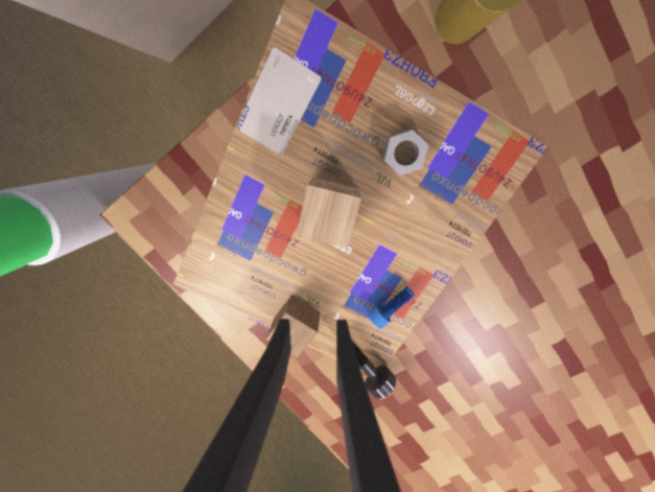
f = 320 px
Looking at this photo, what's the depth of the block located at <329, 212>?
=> ~30.3 centimeters
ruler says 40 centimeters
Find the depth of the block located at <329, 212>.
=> 40 centimeters
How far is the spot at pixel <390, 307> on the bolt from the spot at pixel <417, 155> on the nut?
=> ~23.1 centimeters
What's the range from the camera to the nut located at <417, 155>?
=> ~41.8 centimeters
